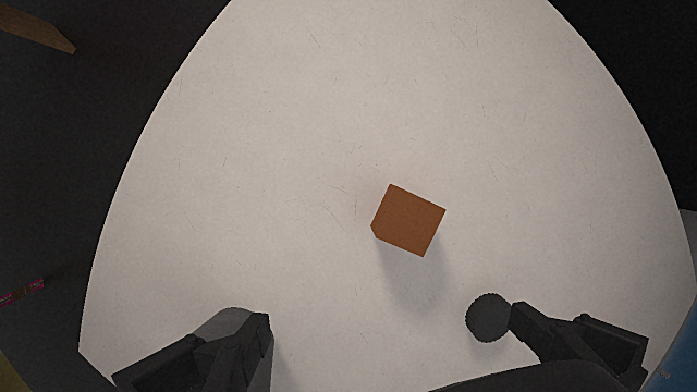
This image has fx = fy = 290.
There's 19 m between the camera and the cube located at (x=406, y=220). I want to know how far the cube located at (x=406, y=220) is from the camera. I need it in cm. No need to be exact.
Roughly 19 cm. The 19 m figure must have the wrong number or unit.
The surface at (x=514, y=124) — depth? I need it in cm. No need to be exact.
22 cm
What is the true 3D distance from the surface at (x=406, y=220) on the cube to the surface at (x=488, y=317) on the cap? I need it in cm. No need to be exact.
13 cm
